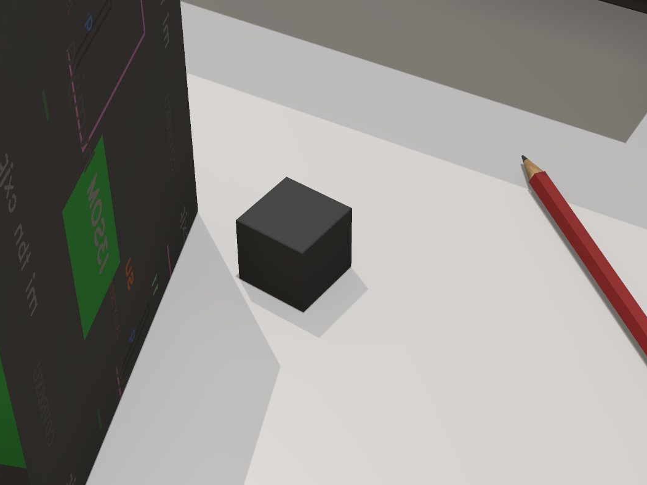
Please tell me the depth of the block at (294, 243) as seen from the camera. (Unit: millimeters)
517
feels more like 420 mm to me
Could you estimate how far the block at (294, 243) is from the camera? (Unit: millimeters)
517
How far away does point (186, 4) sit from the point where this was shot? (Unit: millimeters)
690
